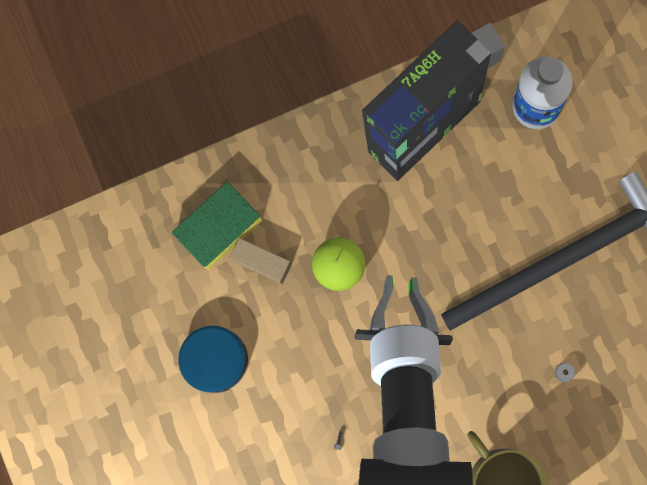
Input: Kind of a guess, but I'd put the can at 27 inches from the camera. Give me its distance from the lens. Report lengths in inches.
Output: 50.7
